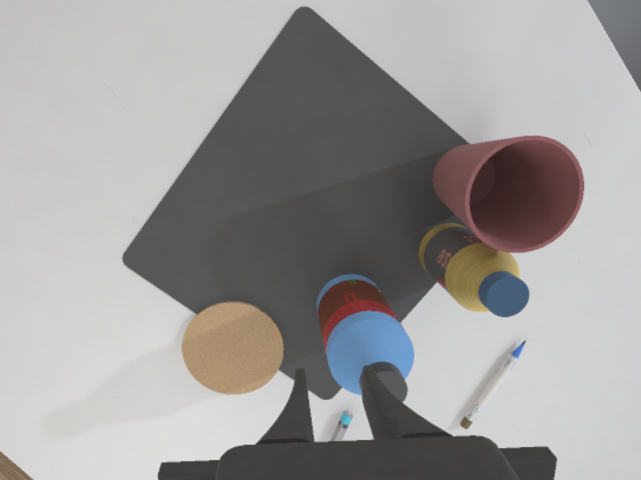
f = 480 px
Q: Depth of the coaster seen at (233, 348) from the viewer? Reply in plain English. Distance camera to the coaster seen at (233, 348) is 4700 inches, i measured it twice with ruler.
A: Roughly 17.9 inches. The 4700 inches figure must have the wrong number or unit.
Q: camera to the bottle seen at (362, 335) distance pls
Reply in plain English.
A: I'd say 13.6 inches.
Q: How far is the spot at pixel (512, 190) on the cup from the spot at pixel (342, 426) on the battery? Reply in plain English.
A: Straight line: 10.9 inches.
